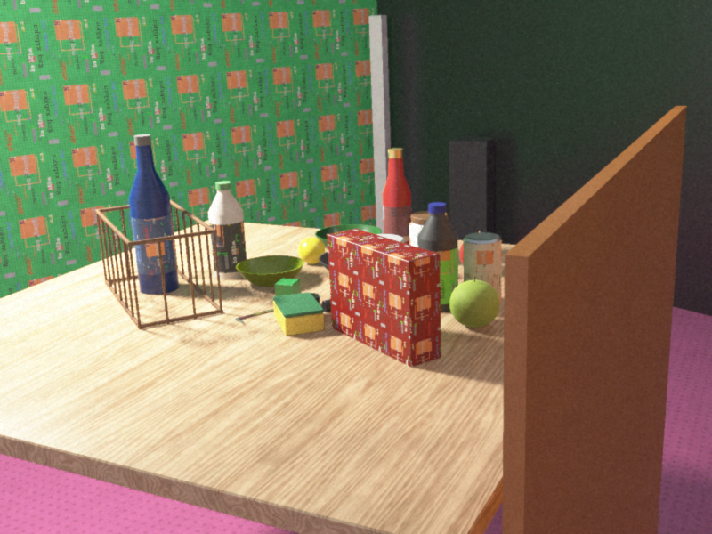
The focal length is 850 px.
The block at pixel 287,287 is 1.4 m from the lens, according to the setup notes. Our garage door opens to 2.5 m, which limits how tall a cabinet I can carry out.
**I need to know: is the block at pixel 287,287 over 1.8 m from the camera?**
no

